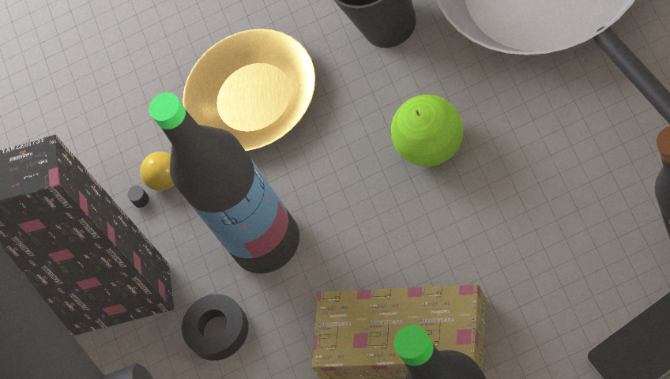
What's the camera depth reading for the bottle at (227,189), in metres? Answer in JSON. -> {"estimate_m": 1.9}
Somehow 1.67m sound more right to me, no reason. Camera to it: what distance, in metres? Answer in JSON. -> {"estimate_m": 1.9}
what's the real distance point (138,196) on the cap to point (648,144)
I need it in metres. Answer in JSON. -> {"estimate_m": 0.55}
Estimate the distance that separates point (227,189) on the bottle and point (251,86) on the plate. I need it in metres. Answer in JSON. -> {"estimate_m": 0.29}
